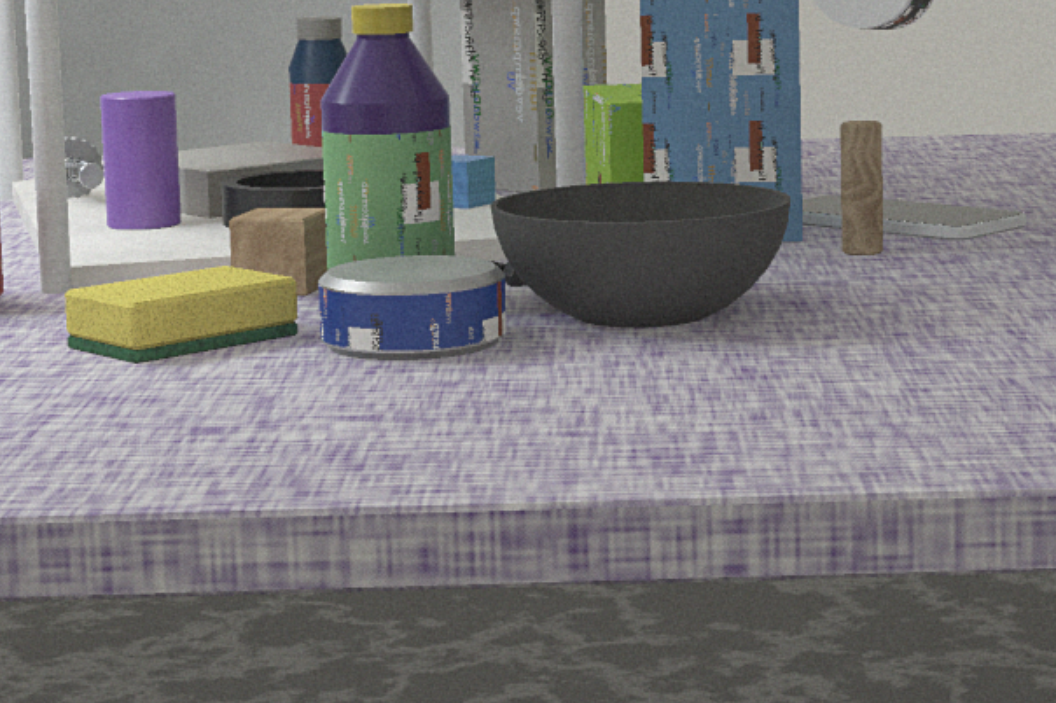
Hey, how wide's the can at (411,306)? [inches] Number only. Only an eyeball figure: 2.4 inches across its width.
3.2
